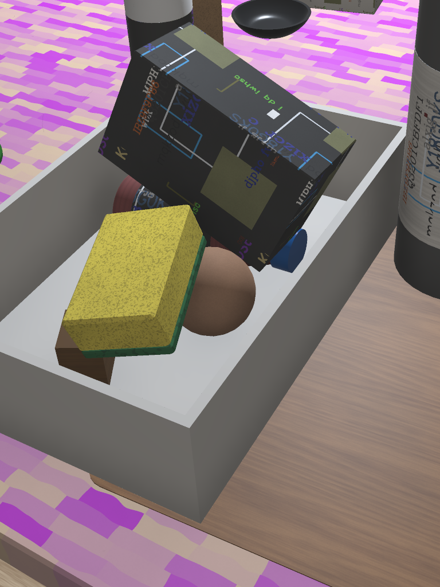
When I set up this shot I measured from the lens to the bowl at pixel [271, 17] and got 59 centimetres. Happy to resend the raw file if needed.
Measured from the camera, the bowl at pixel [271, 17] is 59 centimetres away.
